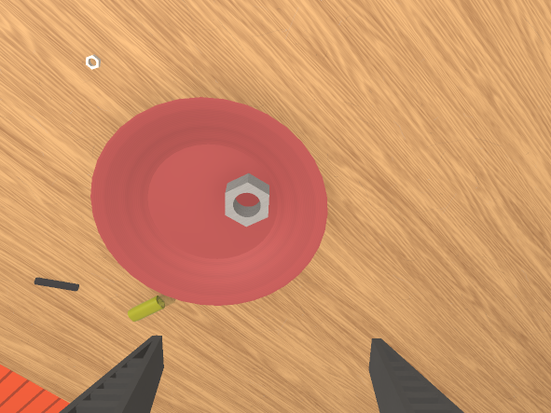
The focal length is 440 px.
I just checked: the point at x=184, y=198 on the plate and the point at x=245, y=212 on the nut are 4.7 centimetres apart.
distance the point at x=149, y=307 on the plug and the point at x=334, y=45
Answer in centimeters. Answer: roughly 24.9 centimetres
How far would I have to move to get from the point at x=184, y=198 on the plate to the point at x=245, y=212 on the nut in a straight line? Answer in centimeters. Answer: 4.7 centimetres
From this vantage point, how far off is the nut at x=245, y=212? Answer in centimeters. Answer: roughly 32.1 centimetres
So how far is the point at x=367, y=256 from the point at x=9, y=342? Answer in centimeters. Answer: roughly 32.5 centimetres
